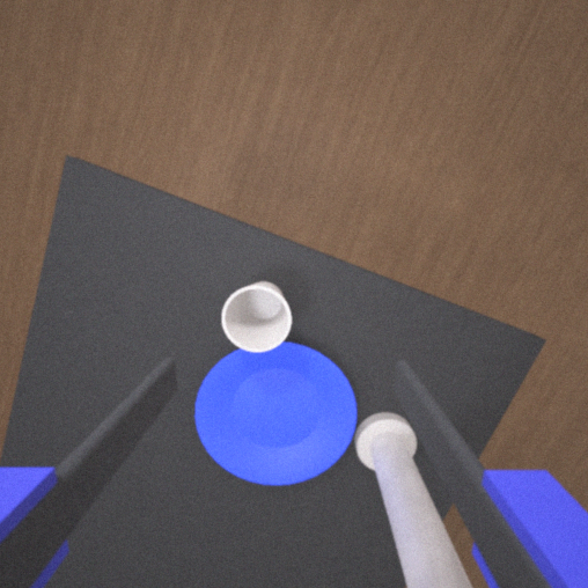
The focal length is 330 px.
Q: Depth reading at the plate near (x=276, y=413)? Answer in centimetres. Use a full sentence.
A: The plate near (x=276, y=413) is at a depth of 49.3 centimetres.
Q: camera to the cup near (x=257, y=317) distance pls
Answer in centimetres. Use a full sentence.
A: Along the camera's viewing axis, the cup near (x=257, y=317) is 45.8 centimetres out.
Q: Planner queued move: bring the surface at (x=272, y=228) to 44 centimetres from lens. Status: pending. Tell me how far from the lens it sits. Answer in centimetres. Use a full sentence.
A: Seen from the camera, the surface at (x=272, y=228) lies at a depth of 132.8 centimetres.
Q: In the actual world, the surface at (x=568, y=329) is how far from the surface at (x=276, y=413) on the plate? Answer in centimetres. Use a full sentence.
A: Taking depth into account, the surface at (x=276, y=413) on the plate and the surface at (x=568, y=329) are 154.6 centimetres apart.
